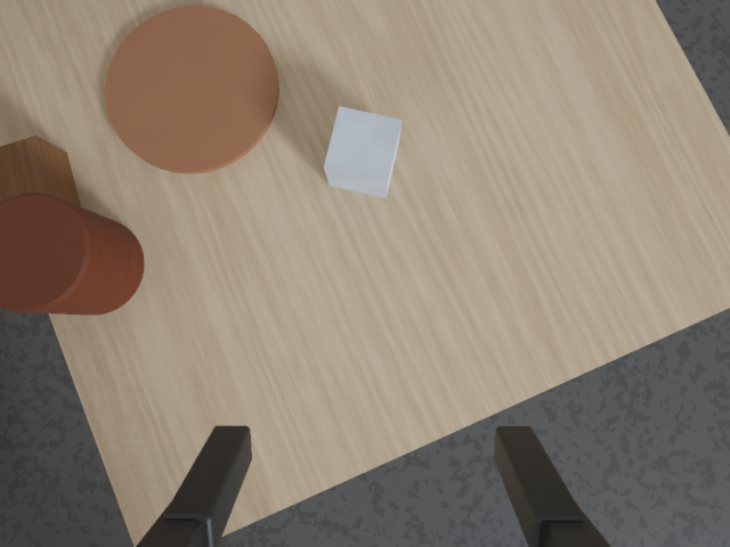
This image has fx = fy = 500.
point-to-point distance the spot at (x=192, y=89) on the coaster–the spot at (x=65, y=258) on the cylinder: 11.3 centimetres
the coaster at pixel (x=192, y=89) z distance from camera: 26.6 centimetres
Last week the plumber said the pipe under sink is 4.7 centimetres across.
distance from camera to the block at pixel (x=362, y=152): 23.3 centimetres
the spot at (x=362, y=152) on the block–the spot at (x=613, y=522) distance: 21.5 centimetres
